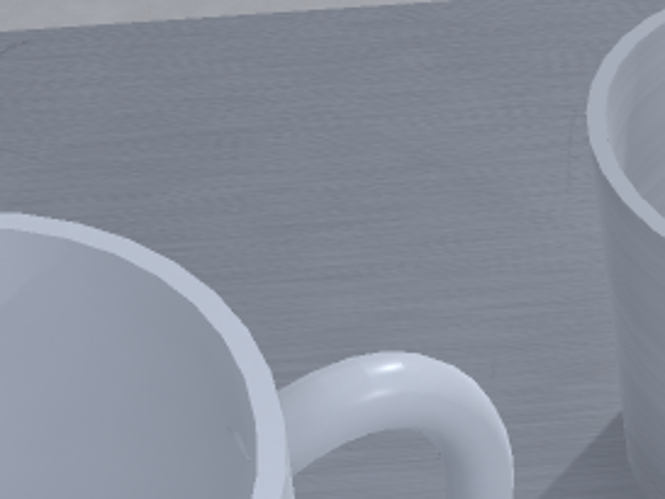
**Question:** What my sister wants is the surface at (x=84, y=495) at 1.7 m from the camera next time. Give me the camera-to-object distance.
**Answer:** 0.213 m

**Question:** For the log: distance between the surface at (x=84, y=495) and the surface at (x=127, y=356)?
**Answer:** 0.036 m

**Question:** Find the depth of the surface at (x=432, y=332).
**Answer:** 0.313 m

